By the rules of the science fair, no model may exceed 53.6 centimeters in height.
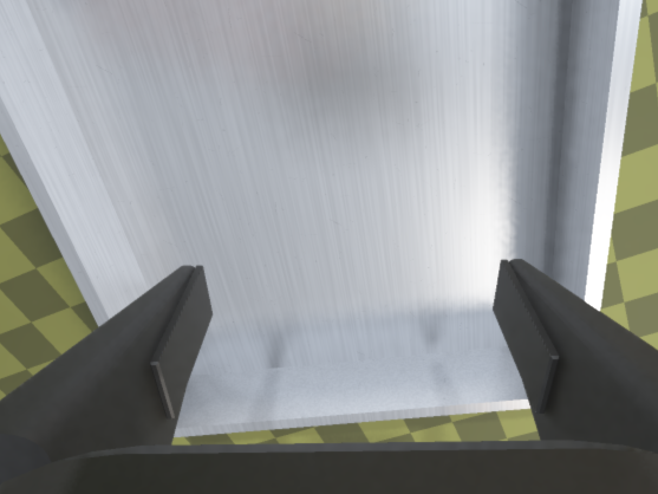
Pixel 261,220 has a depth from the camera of 18.6 centimeters.
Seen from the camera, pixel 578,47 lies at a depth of 14.2 centimeters.
